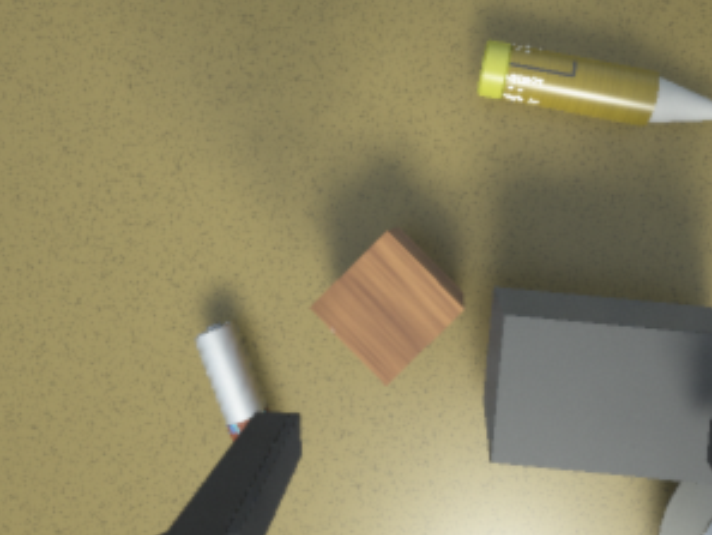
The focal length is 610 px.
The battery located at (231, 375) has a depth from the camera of 8.6 inches.
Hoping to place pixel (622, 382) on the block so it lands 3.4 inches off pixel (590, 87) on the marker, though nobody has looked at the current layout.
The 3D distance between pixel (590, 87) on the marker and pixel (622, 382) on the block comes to 3.6 inches.
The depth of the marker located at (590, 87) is 7.2 inches.
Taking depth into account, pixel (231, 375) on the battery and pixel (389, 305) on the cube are 2.5 inches apart.
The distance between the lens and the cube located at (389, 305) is 7.4 inches.
